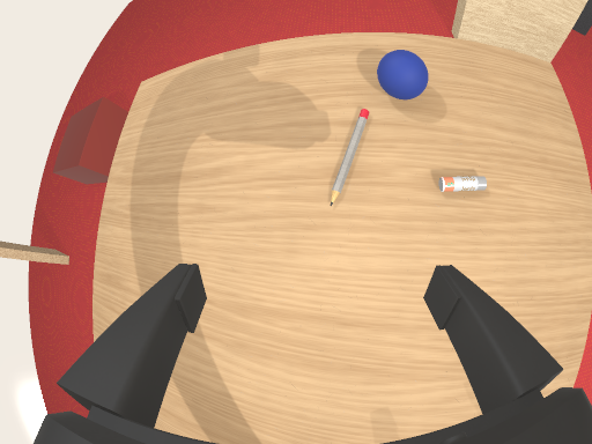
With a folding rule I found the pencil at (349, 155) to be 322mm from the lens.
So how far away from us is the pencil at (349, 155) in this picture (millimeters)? 322mm.
